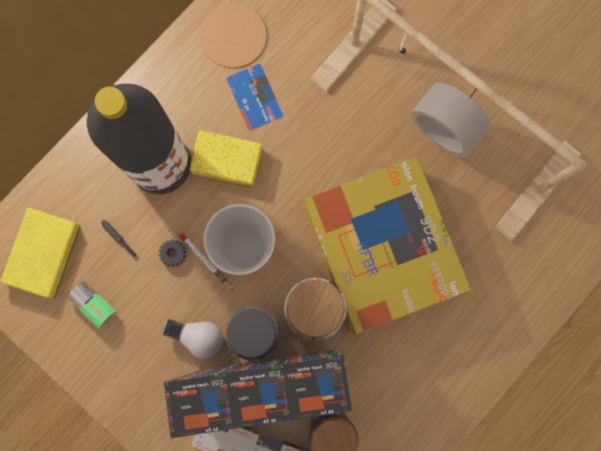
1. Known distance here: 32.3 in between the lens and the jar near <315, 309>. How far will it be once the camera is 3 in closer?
29.3 in.
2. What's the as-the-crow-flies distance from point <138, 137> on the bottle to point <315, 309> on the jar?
9.6 in.
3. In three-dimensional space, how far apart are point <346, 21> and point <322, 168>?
7.1 in.
